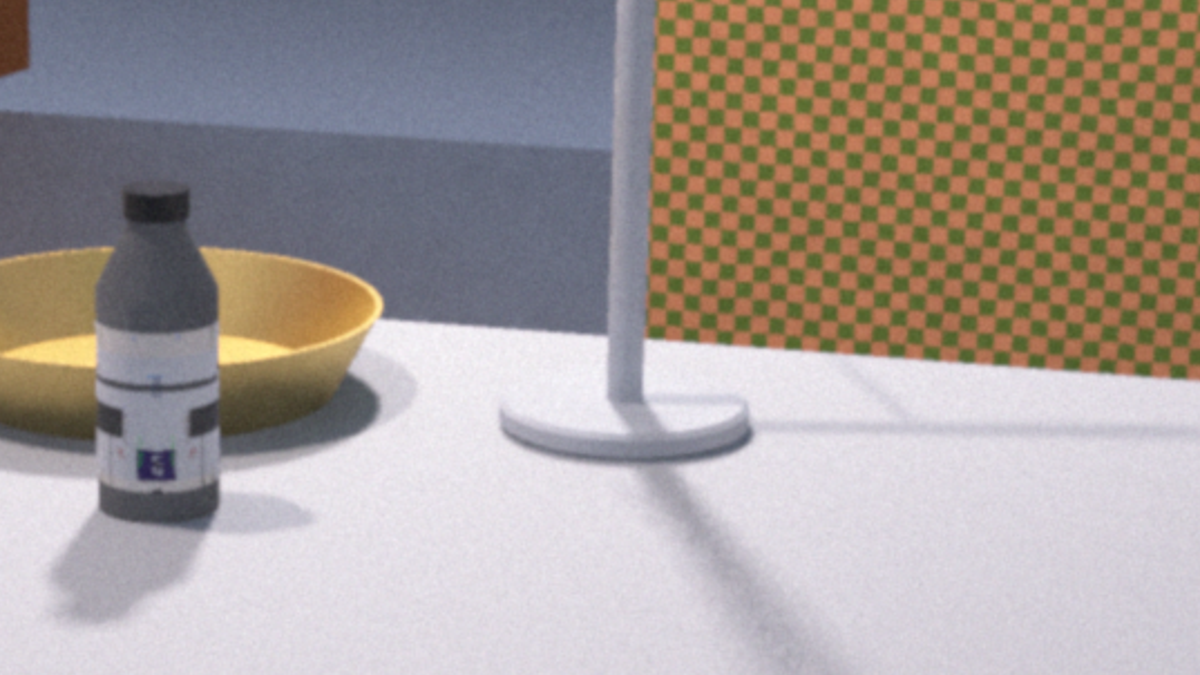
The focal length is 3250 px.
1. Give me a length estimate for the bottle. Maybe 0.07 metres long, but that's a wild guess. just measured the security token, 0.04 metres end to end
Approximately 0.15 metres.
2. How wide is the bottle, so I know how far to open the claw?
About 0.05 metres across.
